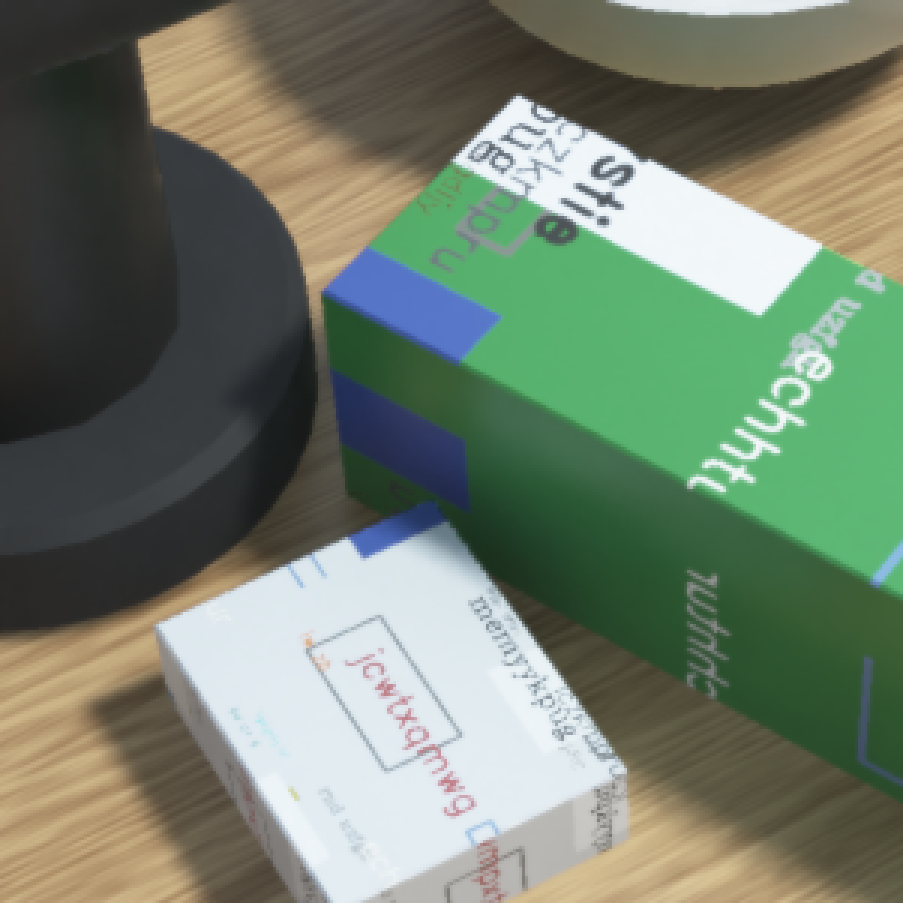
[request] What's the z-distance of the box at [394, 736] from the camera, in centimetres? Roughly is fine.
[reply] Around 70 cm.
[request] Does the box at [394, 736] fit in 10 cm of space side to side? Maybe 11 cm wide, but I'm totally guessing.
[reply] Yes
